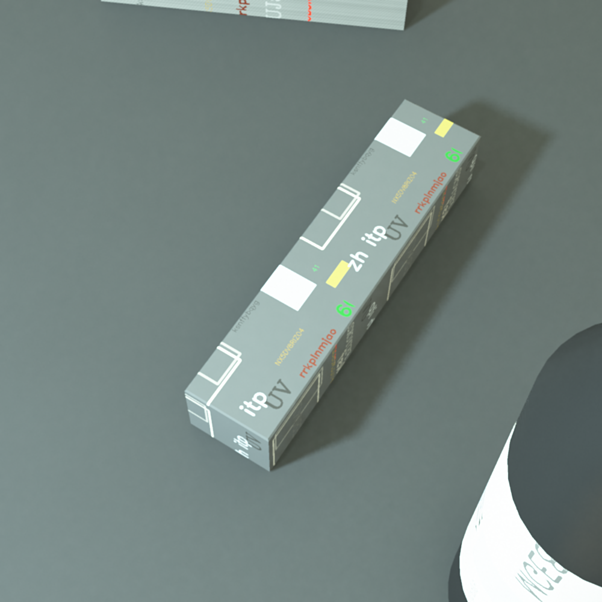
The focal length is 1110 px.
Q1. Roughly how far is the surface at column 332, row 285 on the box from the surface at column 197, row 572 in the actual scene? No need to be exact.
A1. 0.14 meters

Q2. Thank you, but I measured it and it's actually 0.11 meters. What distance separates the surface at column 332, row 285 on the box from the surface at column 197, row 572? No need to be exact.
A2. 0.11 meters

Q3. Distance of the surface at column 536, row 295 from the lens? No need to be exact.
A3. 0.43 meters

